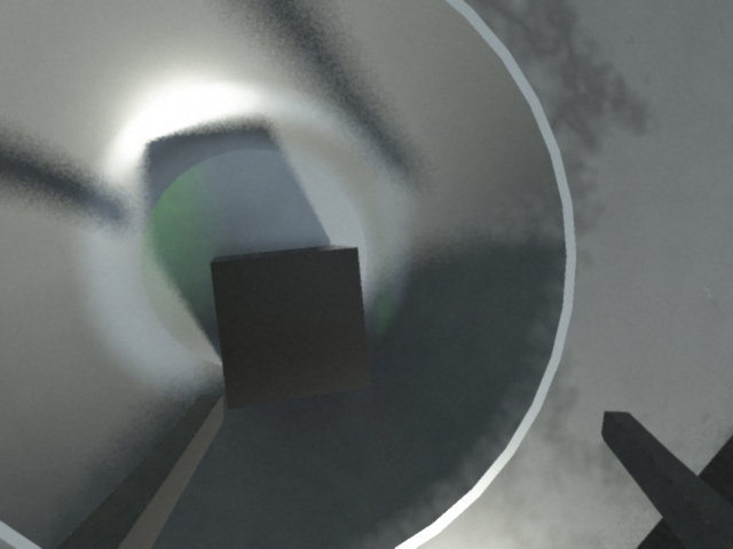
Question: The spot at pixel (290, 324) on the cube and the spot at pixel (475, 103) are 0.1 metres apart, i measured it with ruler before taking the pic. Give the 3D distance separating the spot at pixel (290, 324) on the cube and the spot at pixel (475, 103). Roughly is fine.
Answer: 0.1 metres

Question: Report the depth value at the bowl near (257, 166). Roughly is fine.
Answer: about 0.22 metres

